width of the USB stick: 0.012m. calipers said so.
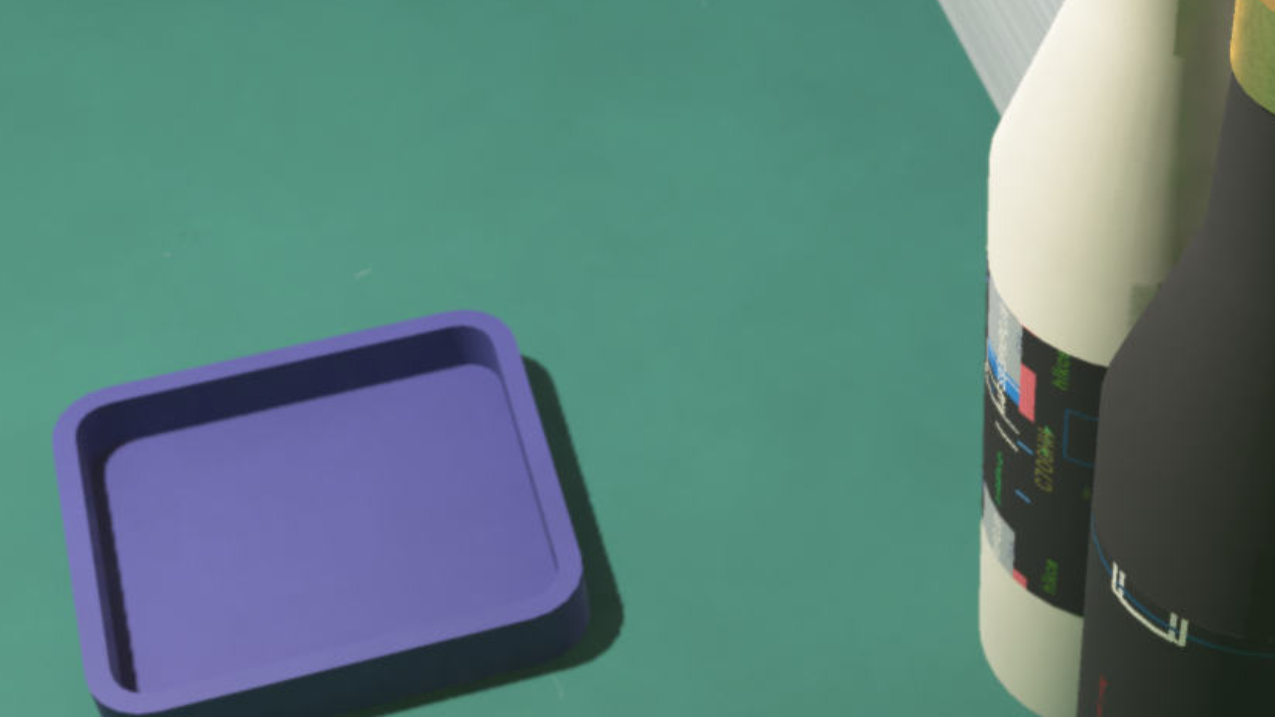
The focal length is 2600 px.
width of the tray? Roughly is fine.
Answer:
0.11m
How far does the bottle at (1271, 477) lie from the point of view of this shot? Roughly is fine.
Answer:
0.4m
